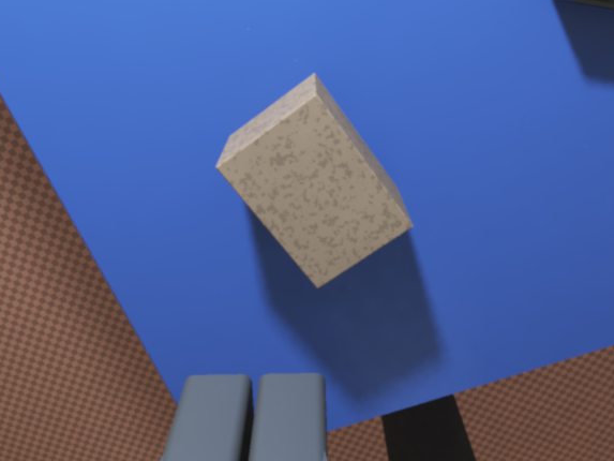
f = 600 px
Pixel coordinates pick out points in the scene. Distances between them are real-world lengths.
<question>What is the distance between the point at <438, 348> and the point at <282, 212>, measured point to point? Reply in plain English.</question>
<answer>Somewhere around 19.1 centimeters.</answer>
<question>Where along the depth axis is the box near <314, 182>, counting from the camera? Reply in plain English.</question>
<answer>32.8 centimeters, roughly.</answer>
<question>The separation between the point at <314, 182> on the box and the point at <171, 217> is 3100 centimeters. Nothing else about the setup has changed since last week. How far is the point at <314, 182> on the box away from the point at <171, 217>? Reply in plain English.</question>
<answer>About 12.7 centimeters, going by the photo. Is 3100 centimeters a typo?</answer>
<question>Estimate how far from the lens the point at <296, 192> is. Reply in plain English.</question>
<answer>Roughly 33 centimeters.</answer>
